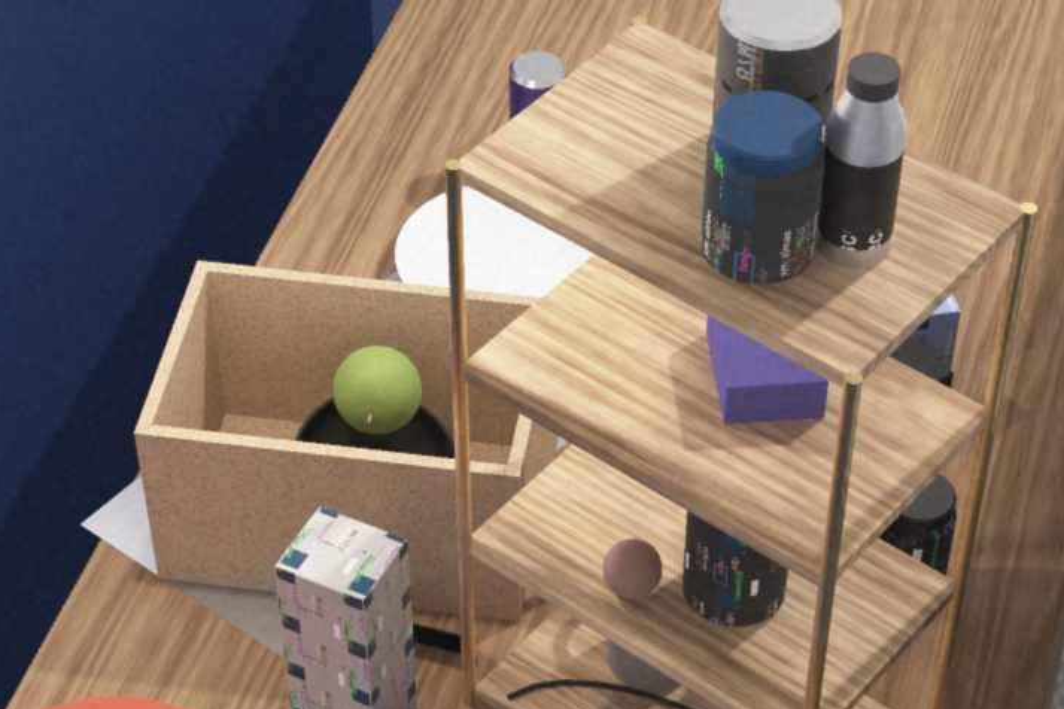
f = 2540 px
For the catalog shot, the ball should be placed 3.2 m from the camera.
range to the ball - 1.8 m
